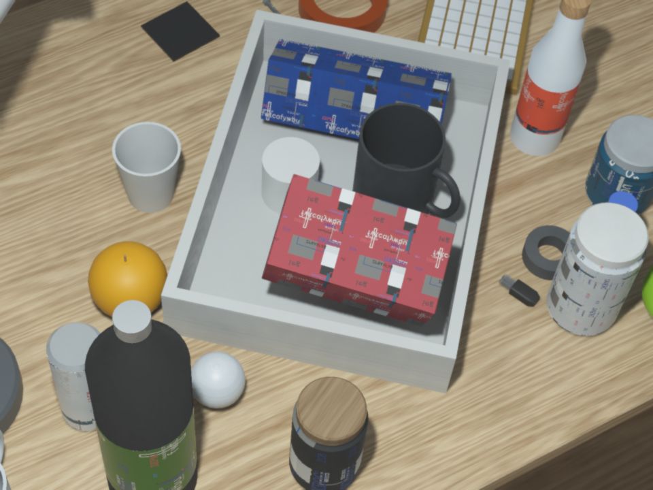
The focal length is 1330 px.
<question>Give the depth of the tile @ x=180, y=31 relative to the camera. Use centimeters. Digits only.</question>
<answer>161.7</answer>
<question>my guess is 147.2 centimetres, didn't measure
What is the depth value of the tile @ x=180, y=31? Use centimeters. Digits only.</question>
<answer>161.7</answer>
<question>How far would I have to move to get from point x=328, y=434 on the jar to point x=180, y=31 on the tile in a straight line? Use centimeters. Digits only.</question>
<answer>62.6</answer>
